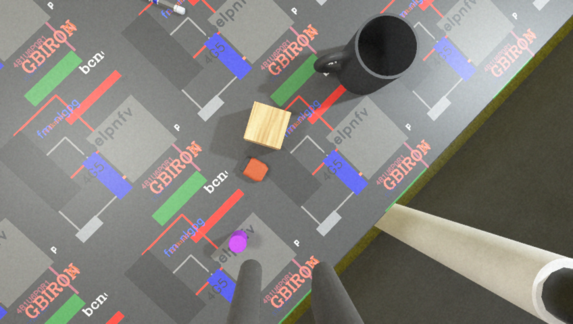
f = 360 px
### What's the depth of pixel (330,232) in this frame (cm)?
46.1 cm.

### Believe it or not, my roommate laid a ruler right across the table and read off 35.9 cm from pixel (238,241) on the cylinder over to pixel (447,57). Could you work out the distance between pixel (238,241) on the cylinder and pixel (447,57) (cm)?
35.9 cm.

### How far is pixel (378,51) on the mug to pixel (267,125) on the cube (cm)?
18 cm.

